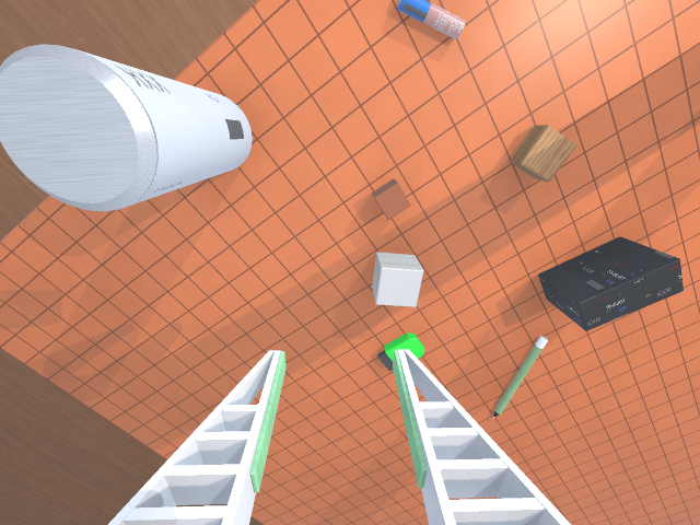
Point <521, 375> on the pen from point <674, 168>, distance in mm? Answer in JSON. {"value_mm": 225}
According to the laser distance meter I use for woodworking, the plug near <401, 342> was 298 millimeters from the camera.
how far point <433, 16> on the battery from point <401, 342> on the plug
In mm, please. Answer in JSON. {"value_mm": 261}
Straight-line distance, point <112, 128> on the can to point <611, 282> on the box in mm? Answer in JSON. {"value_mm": 322}
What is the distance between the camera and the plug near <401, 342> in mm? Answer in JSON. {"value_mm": 298}
